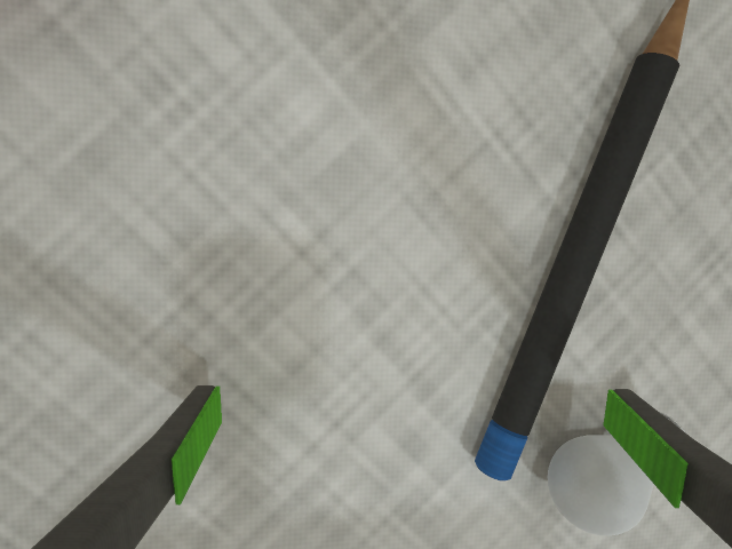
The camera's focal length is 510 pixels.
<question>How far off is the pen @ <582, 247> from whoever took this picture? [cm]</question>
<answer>13.3 cm.</answer>
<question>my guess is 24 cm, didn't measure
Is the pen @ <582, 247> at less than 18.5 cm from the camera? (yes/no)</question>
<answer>Yes.</answer>
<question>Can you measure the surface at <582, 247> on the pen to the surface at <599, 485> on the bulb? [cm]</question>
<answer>6.1 cm.</answer>
